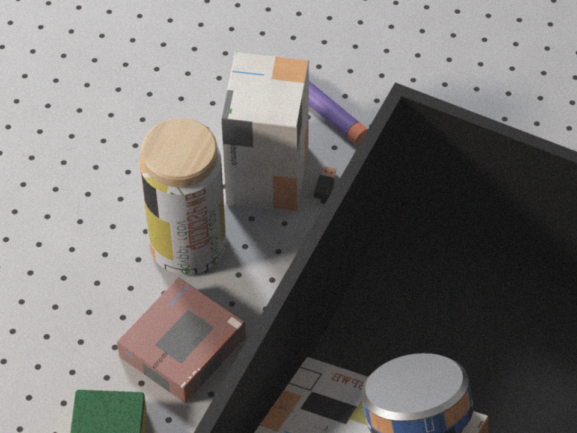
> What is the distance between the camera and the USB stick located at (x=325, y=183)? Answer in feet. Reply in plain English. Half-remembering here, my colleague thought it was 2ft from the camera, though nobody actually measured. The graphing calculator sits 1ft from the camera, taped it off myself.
That's 6ft.
